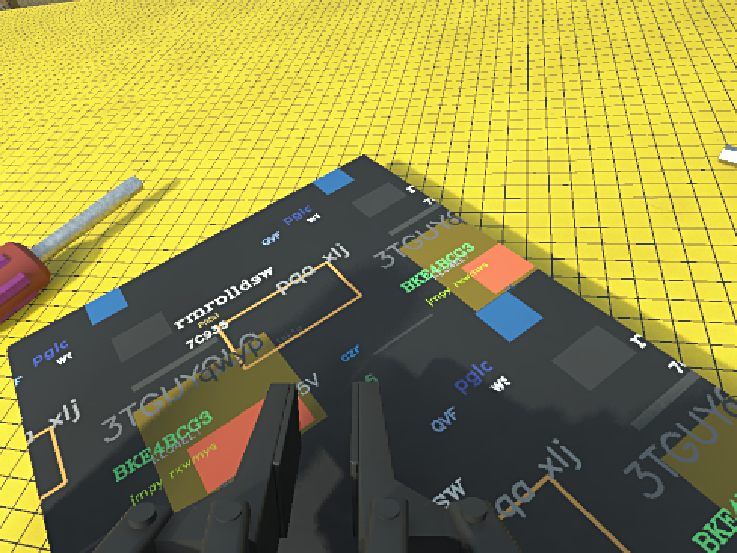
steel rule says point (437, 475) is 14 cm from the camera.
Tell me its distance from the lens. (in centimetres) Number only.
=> 14
